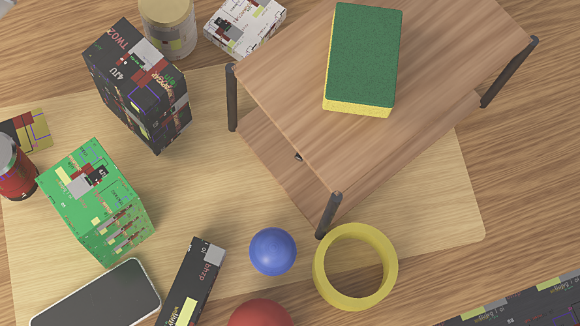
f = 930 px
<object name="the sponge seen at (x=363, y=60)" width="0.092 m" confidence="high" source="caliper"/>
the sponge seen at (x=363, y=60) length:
0.148 m
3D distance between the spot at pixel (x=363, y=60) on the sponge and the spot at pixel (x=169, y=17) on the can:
0.359 m
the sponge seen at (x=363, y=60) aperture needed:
0.092 m
